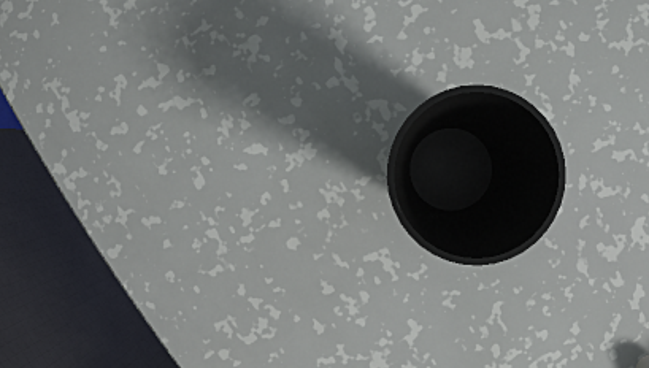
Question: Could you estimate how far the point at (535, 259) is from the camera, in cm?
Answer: Close to 37.3 cm.

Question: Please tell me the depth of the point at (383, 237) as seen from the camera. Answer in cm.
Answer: That's 37.9 cm.

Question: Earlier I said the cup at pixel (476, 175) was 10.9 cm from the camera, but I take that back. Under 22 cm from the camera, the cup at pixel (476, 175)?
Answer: No

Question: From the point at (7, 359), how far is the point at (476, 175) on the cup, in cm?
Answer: About 51.6 cm.

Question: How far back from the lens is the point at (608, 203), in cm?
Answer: Roughly 36.7 cm.

